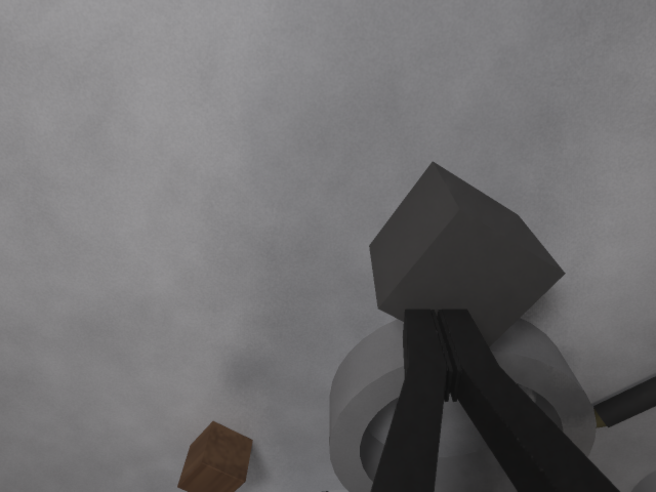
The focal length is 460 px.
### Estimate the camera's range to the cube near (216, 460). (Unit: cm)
18.9 cm

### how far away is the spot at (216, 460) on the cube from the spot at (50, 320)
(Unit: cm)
8.6 cm

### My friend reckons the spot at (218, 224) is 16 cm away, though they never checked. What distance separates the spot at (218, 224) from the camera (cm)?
15.5 cm

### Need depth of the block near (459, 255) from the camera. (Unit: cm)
11.9 cm

